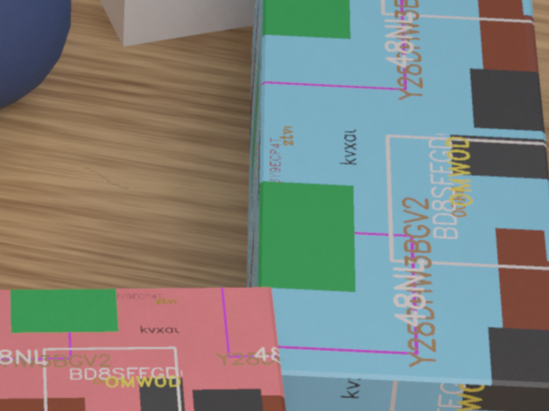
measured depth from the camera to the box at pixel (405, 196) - 0.679 m
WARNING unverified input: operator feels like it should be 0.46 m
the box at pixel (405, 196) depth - 0.679 m
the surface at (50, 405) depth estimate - 0.569 m
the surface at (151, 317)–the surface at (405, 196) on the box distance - 0.107 m
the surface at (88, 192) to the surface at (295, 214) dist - 0.12 m
